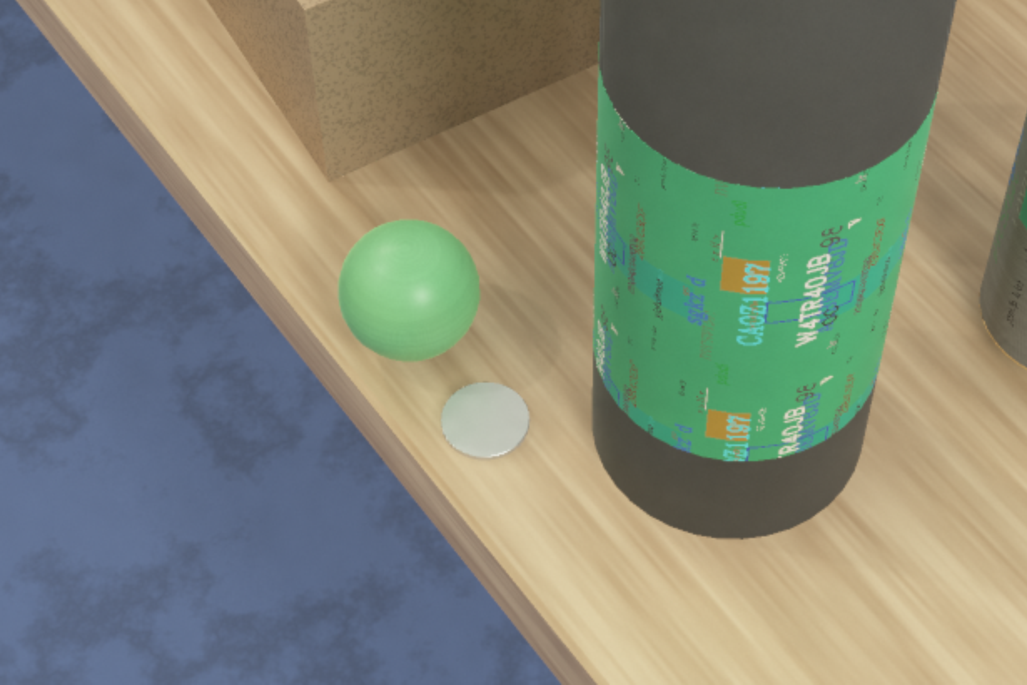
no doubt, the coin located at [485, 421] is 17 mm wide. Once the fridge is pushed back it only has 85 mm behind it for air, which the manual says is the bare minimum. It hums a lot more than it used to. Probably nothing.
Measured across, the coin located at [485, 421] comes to 17 mm.
